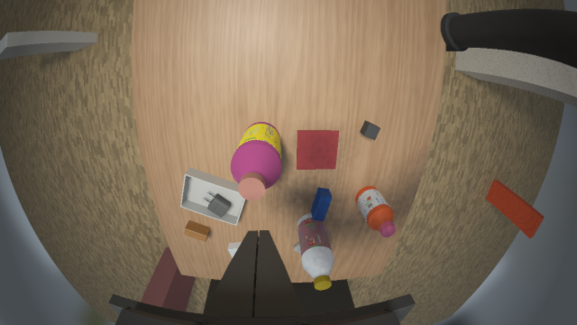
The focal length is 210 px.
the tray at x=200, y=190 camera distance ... 42.9cm
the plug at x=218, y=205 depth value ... 41.7cm
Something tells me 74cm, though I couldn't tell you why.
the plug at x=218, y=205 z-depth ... 41.7cm
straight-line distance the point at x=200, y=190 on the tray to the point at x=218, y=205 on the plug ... 5.4cm
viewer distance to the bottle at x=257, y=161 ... 25.3cm
